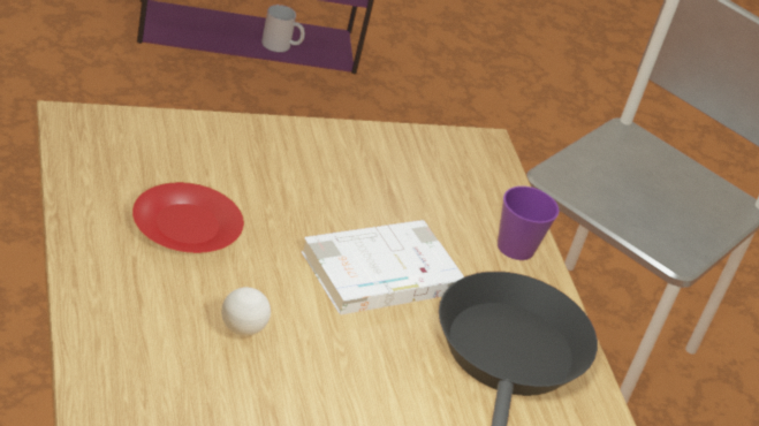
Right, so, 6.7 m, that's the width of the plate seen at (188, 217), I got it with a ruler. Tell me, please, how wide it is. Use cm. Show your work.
6.7 m can't be right, so I'll go by the picture.
Depth ~ 210.0 cm
Edges: (133, 217), (242, 217)
Size in the image = 242 - 133 = 109 px
Focal length ~ 1420 px
Physical size = depth * size in the image / focal length = 210.0 * 109 / 1420 = 16.1 cm
